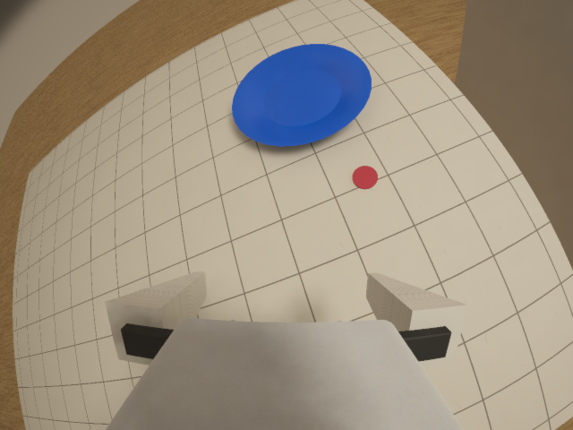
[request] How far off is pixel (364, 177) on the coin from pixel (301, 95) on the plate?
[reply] Roughly 138 millimeters in a straight line.
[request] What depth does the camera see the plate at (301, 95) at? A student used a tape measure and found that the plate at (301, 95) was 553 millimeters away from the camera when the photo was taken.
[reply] It's 553 millimeters.
